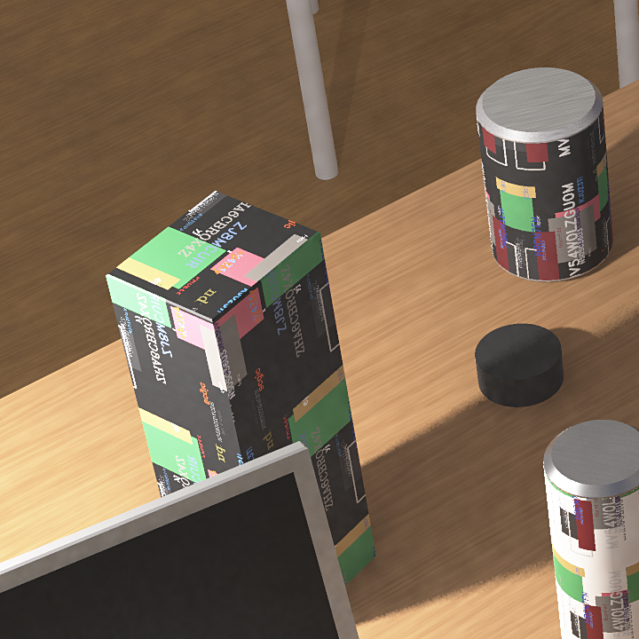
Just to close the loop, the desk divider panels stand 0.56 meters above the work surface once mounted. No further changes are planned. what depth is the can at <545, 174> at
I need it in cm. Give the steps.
Actual size ≈ 12.7 cm
Opposite edges: (536, 68), (552, 282)
Apparent size = √((552 − 536)² + (282 − 68)²) = 215 px
Focal length ≈ 2380 px
Distance from the camera = focal length × actual size / apparent size = 2380 × 12.7 / 215 = 140.6 cm
